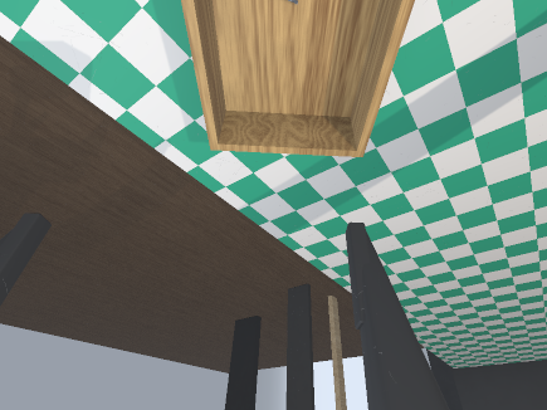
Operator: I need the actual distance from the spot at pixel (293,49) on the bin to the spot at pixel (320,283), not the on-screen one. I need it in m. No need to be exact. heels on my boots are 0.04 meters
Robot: 2.31
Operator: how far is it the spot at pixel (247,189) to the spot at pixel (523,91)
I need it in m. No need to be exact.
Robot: 0.33
